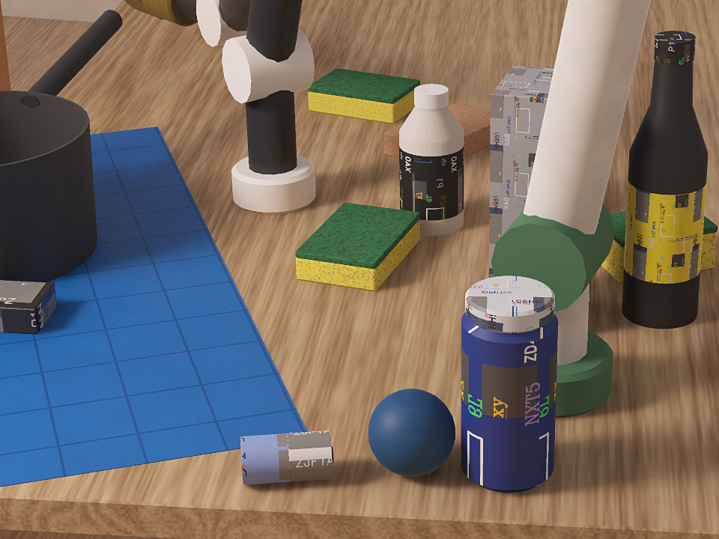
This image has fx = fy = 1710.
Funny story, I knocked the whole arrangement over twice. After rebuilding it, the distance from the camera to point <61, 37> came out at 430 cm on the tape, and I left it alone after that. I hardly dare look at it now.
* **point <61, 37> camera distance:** 430 cm
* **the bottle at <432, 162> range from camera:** 132 cm
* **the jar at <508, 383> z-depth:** 97 cm
